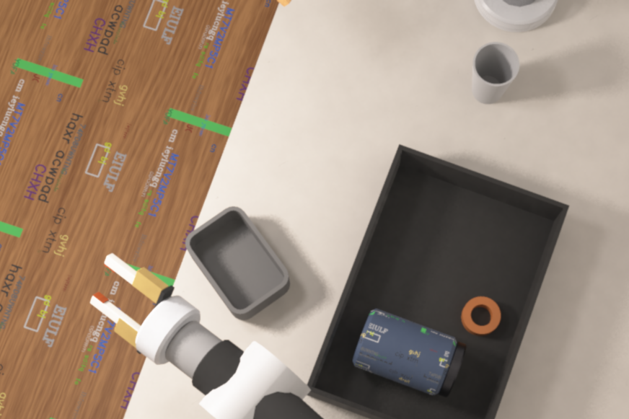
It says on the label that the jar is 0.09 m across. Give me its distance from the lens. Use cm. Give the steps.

Actual span = 9.0 cm (from the question)
Opposite edges: (398, 382), (420, 325)
Span in the image = √((420 - 398)² + (382 - 325)²) = 61 px
Focal length ≈ 1130 px
Depth = focal length · actual span / span in the image = 1130 · 9.0 / 61 = 166.7 cm
